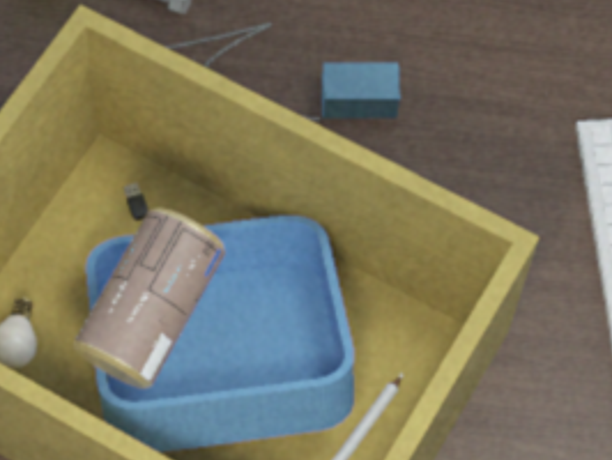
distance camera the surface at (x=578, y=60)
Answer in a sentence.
Relative to the camera, the surface at (x=578, y=60) sits at a depth of 1.65 metres.
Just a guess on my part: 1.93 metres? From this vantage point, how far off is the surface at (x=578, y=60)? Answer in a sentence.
Relative to the camera, the surface at (x=578, y=60) sits at a depth of 1.65 metres.
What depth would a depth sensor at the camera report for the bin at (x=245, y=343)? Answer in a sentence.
The bin at (x=245, y=343) has a depth from the camera of 1.48 metres.
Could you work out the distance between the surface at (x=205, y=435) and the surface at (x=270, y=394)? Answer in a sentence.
The direct distance between the surface at (x=205, y=435) and the surface at (x=270, y=394) works out to 0.06 metres.
